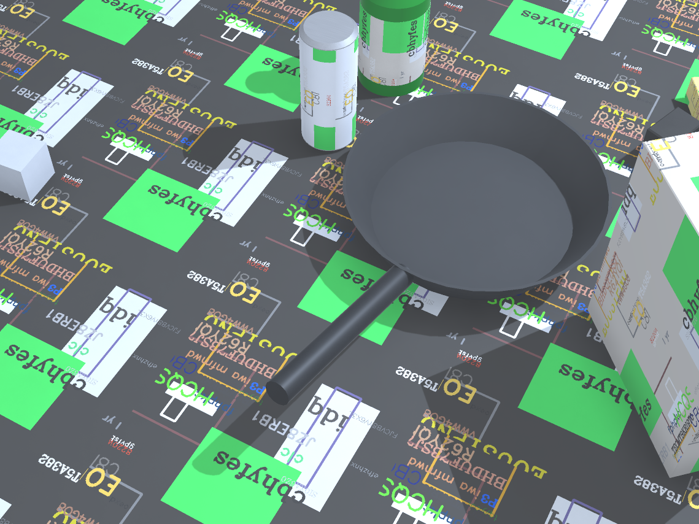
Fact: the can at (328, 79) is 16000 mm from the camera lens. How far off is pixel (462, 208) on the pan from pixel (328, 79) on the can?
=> I get 171 mm.
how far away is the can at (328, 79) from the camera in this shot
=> It looks closer to 957 mm, so I'd double-check that 16000 mm.
